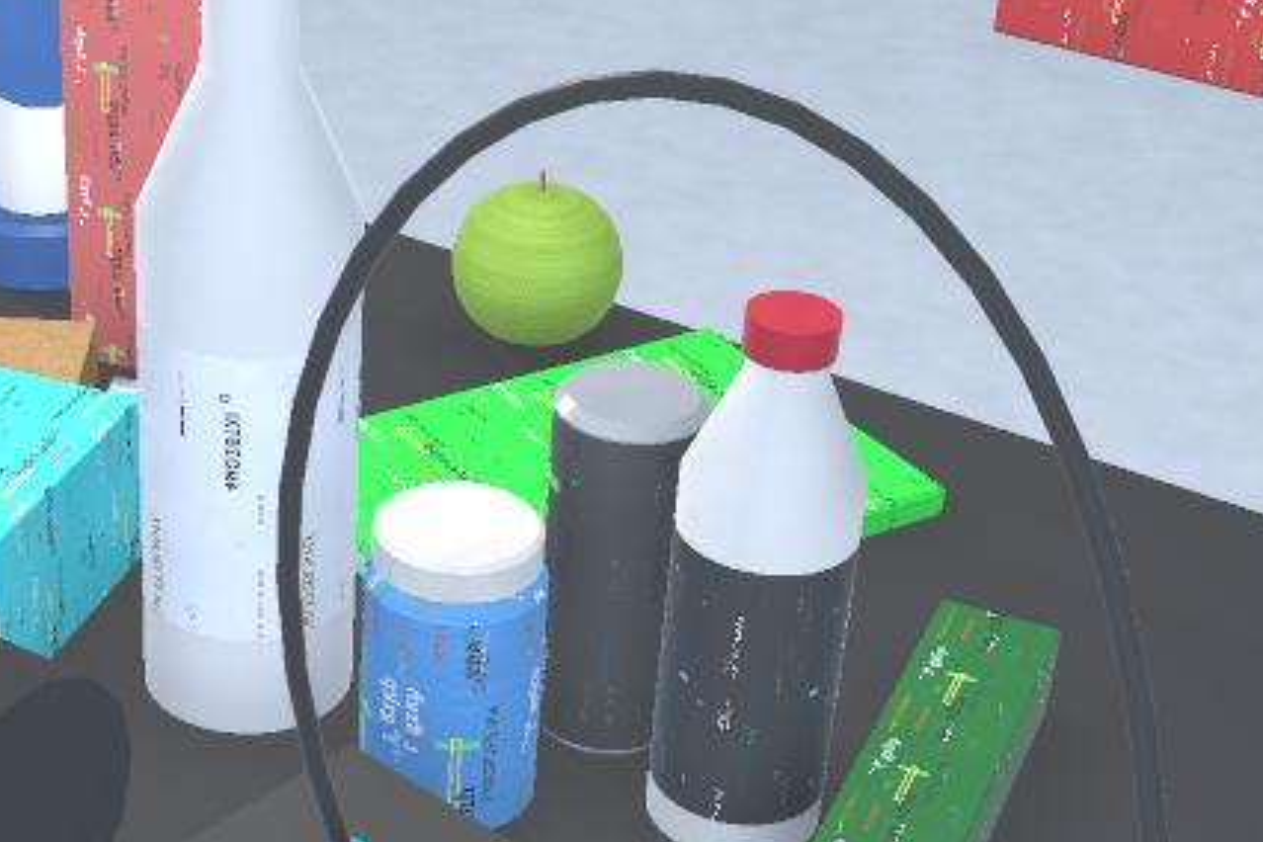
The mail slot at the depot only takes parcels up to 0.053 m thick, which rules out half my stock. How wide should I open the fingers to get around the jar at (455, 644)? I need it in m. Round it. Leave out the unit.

0.06

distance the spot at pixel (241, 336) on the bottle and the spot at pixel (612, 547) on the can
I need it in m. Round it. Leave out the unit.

0.14

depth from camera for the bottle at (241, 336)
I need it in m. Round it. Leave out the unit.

0.82

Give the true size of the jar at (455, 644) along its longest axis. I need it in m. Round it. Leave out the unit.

0.1

